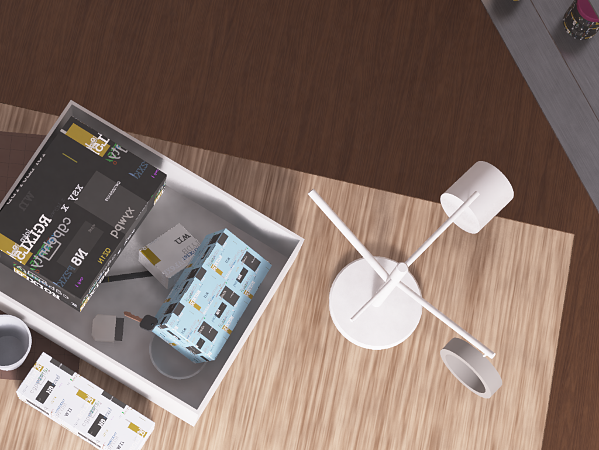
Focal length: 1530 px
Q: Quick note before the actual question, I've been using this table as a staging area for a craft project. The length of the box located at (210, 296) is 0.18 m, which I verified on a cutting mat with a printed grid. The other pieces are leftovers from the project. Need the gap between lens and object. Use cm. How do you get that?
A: Actual span ≈ 18.0 cm (given)
Opposite edges: (177, 350), (244, 243)
Apparent span = √((244 − 177)² + (350 − 243)²) = 126 px
Depth = focal length × actual span ÷ apparent span = 1530 × 18.0 ÷ 126 = 218.6 cm
